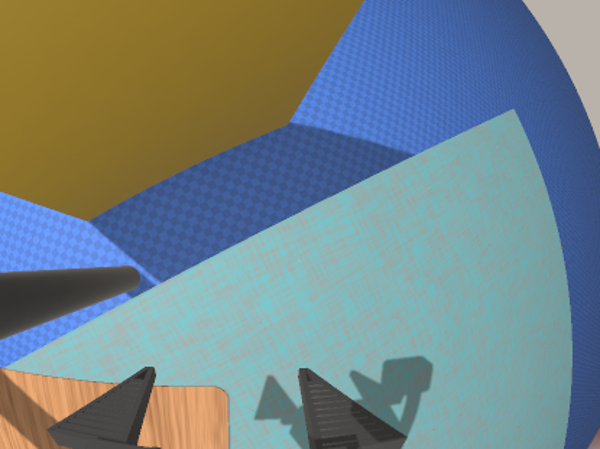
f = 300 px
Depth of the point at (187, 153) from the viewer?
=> 899 mm
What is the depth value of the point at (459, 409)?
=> 288 mm
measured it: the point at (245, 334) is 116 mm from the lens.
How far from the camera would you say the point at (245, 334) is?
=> 116 mm
